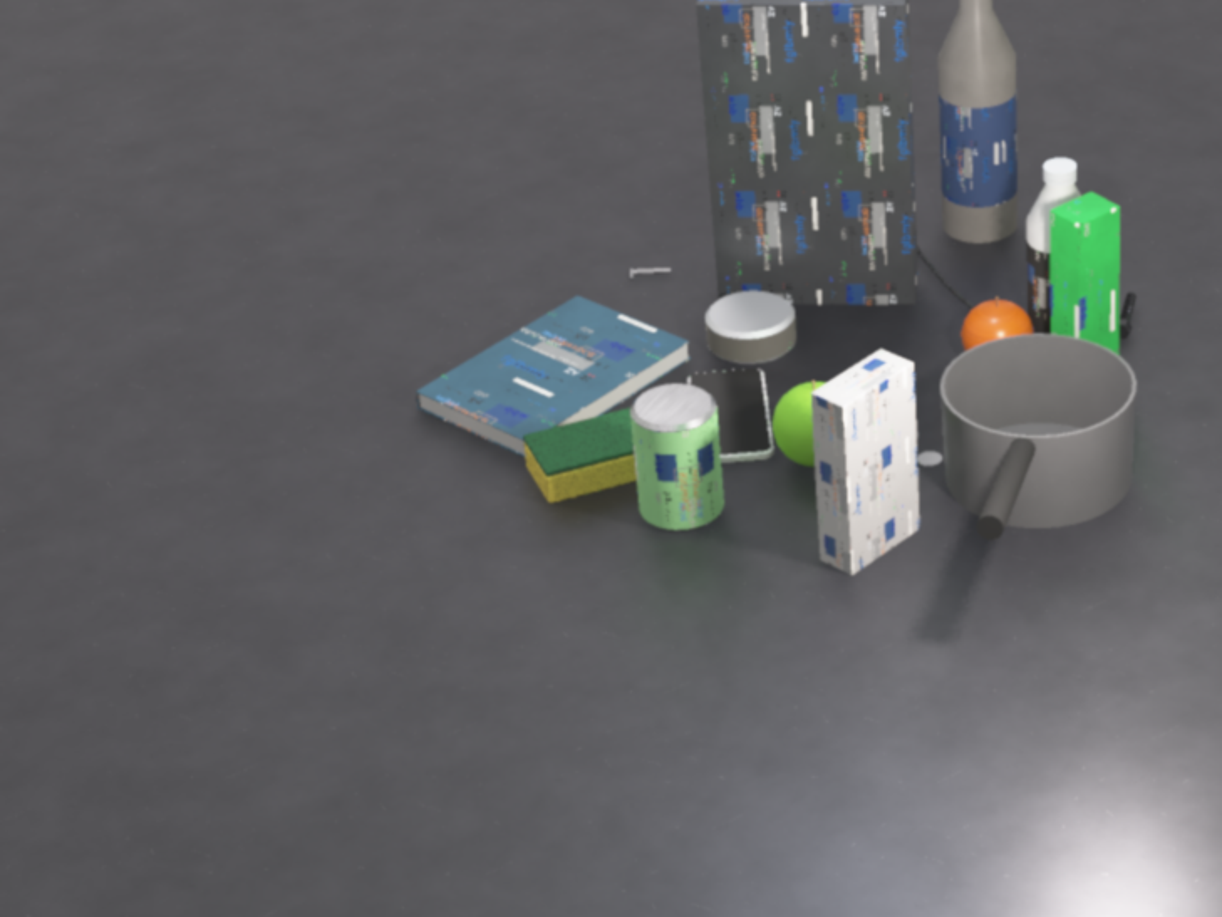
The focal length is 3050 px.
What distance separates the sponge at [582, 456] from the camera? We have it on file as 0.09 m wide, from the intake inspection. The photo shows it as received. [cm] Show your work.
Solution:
Actual size = 9.0 cm (your figure)
Edges: (529, 470), (632, 444)
Size in pixels = sqrt((632 - 529)^2 + (470 - 444)^2) = 106 px
Distance from the camera = focal length * actual size / size in pixels = 3050 * 9.0 / 106 = 259.0 cm
